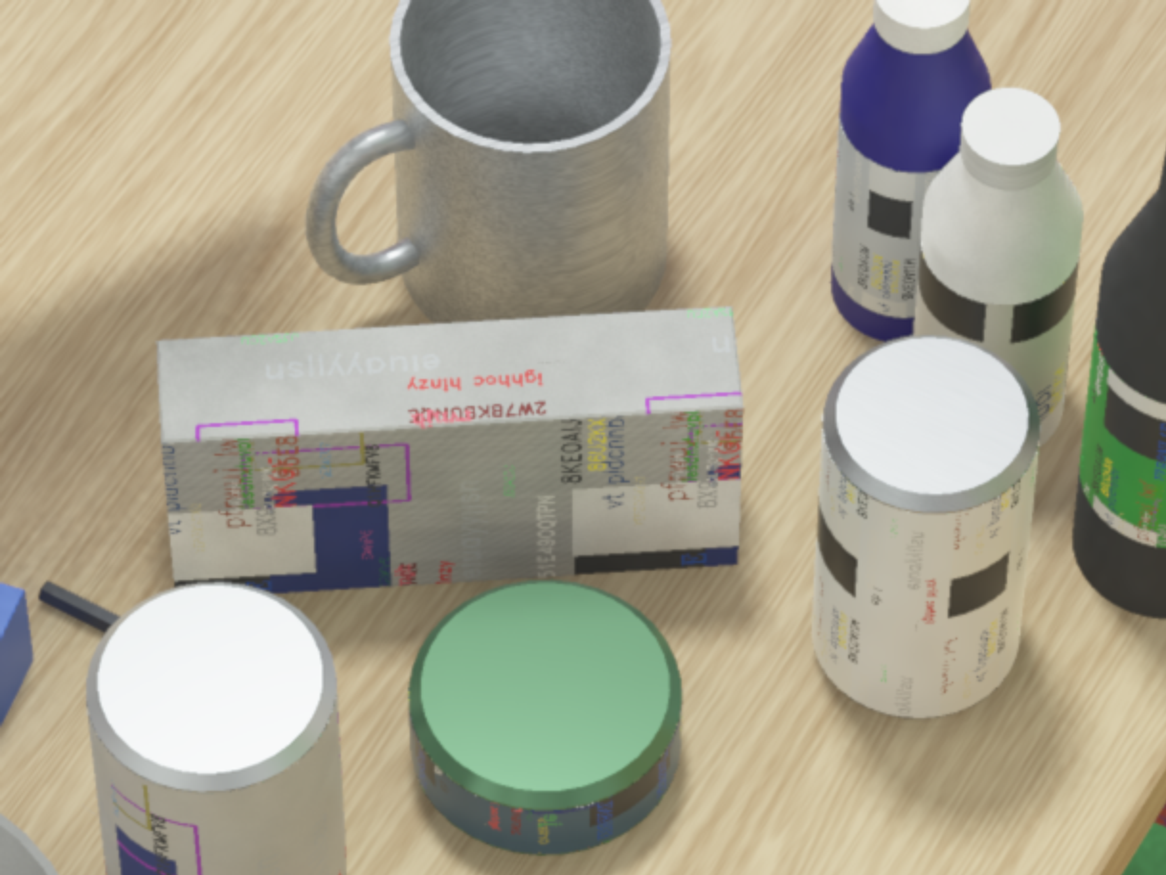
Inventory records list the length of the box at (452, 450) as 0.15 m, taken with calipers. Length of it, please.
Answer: 0.15 m
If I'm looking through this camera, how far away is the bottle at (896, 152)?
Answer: 1.71 m
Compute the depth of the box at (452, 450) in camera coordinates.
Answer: 1.68 m
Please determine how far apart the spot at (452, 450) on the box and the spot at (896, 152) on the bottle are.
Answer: 0.14 m
